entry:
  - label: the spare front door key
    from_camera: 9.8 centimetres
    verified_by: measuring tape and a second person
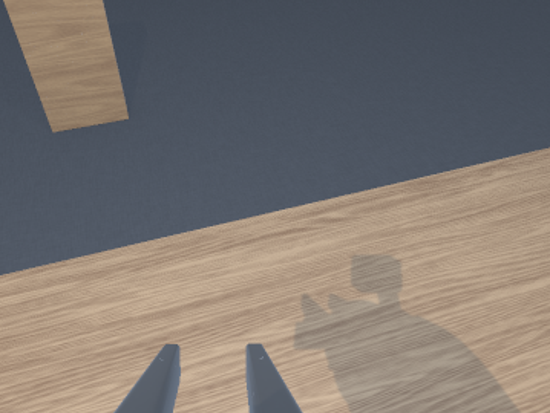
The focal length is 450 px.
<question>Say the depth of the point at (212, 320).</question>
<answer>42.7 centimetres</answer>
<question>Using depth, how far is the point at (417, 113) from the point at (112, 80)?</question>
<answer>129.4 centimetres</answer>
